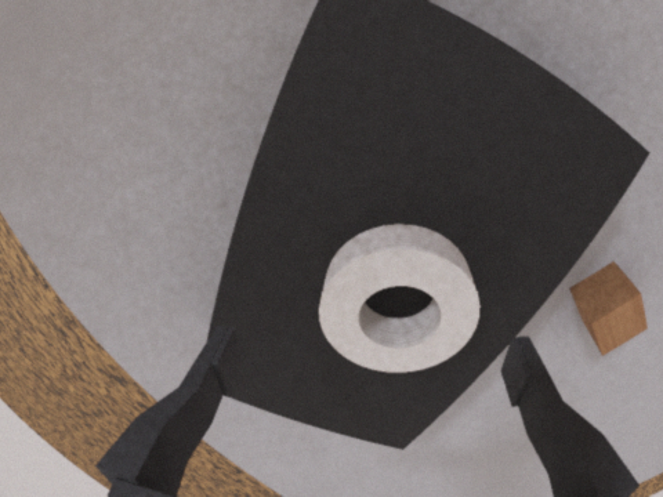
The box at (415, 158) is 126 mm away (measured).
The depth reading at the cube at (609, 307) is 166 mm.
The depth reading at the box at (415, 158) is 126 mm.
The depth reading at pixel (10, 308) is 1676 mm.
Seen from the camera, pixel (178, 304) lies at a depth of 242 mm.
